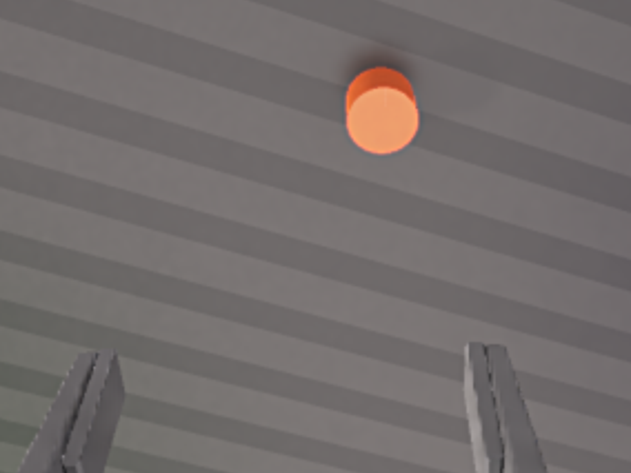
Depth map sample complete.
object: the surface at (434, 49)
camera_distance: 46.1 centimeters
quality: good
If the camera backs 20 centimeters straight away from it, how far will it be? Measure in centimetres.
That comes to 66.1 centimeters.
